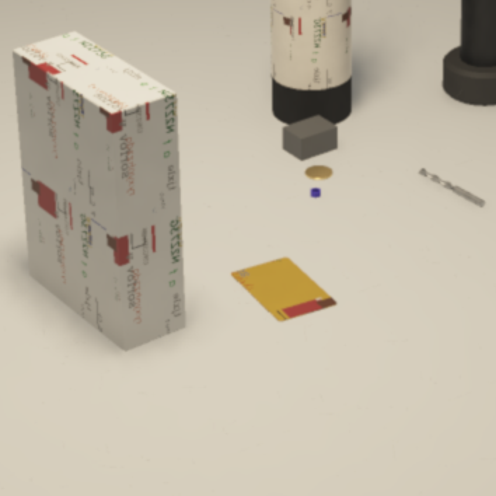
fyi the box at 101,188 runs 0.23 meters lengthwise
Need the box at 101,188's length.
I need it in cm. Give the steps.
Physical size: about 23.0 cm (from the question)
There's nothing to calculate: the length is 23.0 cm.
